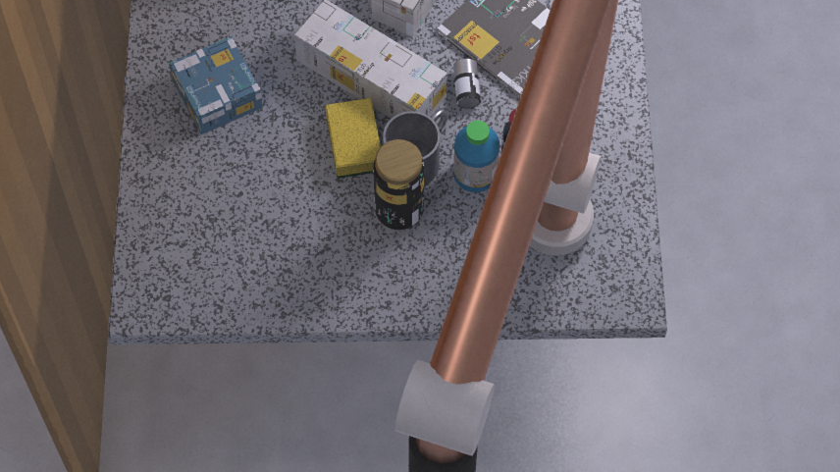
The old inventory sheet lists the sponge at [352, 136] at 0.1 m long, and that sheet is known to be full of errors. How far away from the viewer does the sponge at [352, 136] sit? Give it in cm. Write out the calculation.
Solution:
Real size ≈ 10.3 cm
Opposite edges: (347, 101), (360, 174)
Size in the image = √((360 - 347)² + (174 - 101)²) = 74 px
Focal length ≈ 2000 px
Distance = focal length · real size / size in the image = 2000 · 10.3 / 74 = 278.4 cm
